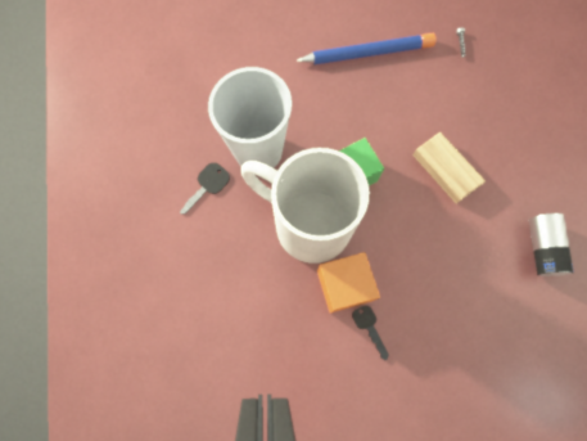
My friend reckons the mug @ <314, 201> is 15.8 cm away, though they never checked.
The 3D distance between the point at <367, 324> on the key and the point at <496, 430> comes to 13.2 cm.
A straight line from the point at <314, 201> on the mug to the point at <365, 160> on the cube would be 6 cm long.
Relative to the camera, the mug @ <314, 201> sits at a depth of 40.3 cm.
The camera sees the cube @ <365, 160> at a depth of 38.3 cm.
